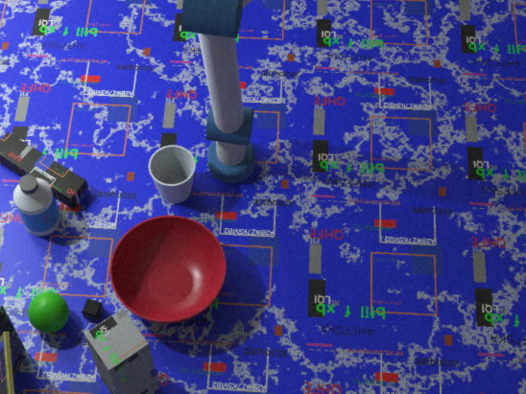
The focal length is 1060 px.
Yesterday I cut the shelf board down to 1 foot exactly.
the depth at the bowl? 5.9 feet
